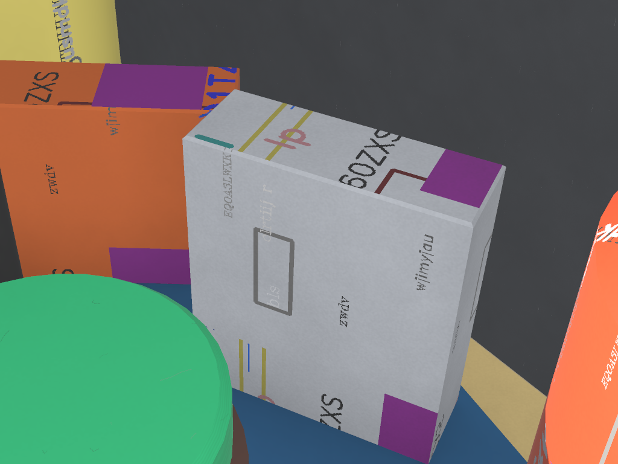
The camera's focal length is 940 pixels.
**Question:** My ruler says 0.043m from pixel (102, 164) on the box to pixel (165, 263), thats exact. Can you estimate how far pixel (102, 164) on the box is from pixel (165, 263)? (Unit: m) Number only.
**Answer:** 0.043

